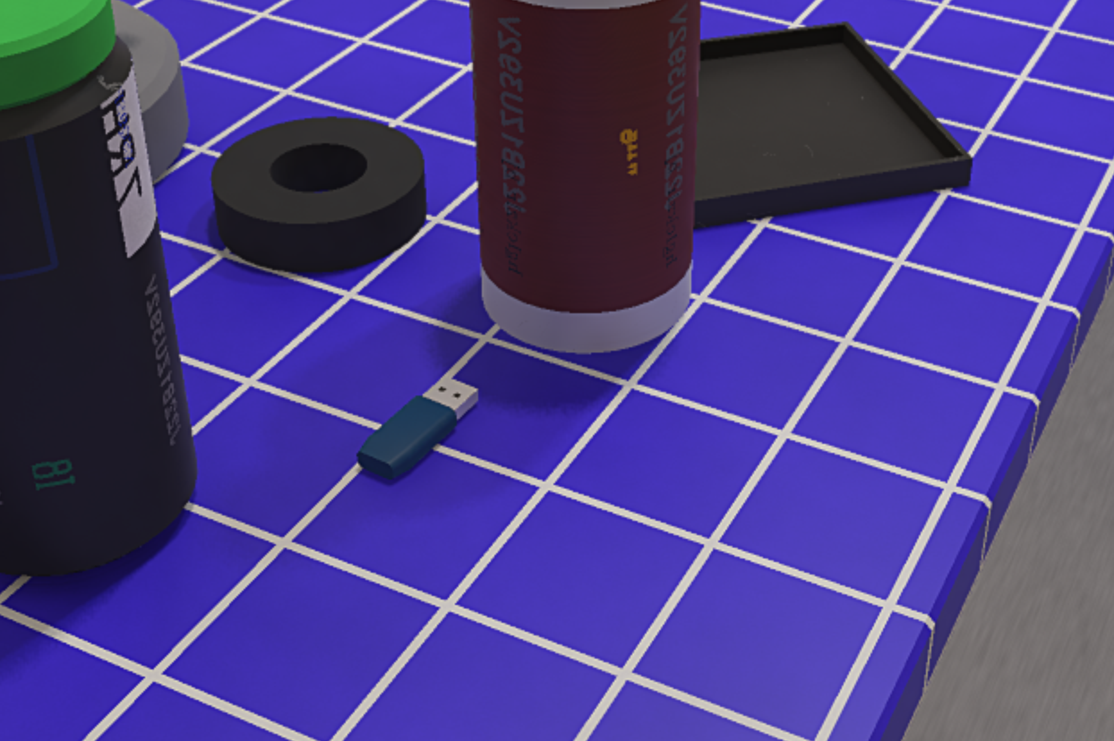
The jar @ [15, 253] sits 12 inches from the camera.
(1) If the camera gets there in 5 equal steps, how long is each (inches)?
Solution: 2.4 inches
